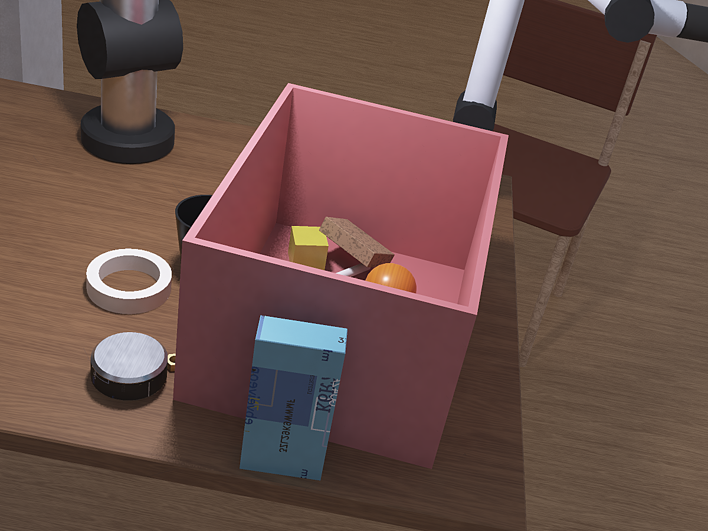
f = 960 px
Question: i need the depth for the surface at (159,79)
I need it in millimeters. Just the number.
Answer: 3663

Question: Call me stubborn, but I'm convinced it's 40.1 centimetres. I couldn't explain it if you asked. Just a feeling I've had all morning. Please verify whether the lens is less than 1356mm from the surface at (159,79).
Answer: Nope

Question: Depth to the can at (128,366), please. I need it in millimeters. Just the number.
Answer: 1063

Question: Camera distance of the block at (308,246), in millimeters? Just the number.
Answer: 1284

